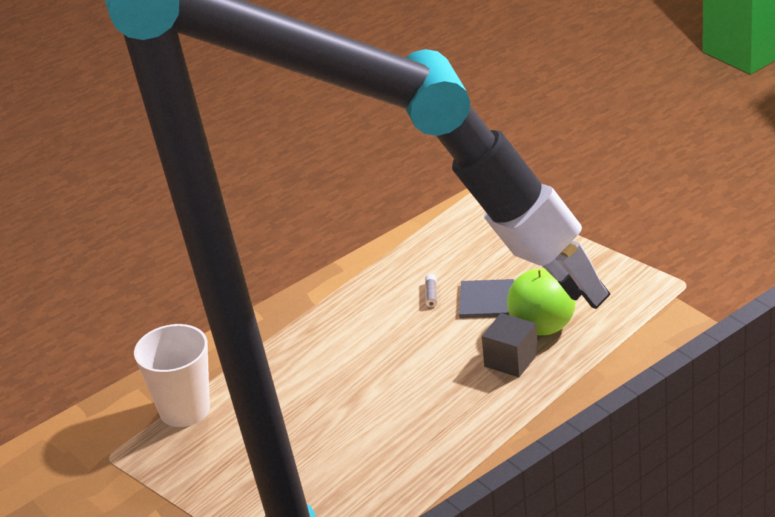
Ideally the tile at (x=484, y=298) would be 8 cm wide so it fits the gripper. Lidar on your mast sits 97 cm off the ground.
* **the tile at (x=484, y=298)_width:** 6 cm
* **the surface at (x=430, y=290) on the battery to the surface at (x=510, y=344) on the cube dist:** 18 cm
